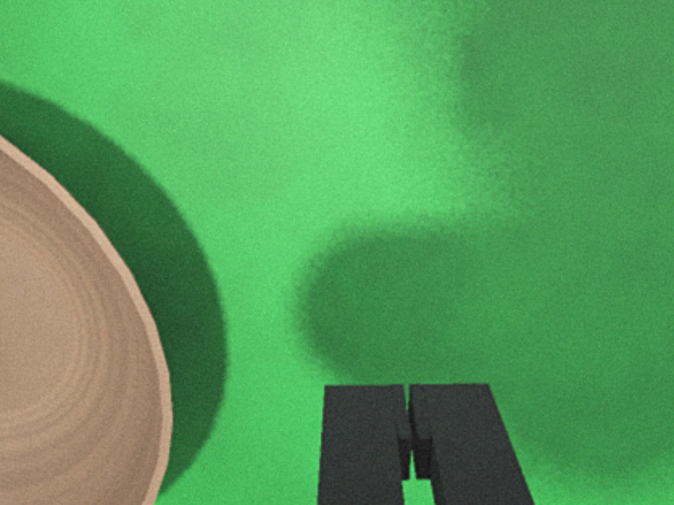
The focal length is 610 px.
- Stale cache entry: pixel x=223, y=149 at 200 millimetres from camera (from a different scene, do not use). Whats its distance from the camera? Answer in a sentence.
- The range from the camera to pixel x=223, y=149 is 208 millimetres.
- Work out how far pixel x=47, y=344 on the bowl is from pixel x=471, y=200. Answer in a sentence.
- A straight line from pixel x=47, y=344 on the bowl to pixel x=471, y=200 would be 165 millimetres long.
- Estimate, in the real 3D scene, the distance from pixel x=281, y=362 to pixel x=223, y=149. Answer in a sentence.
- Measured in 3D, the distance from pixel x=281, y=362 to pixel x=223, y=149 is 82 millimetres.
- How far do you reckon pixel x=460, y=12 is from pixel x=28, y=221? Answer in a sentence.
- In the real scene, pixel x=460, y=12 and pixel x=28, y=221 are separated by 161 millimetres, point to point.
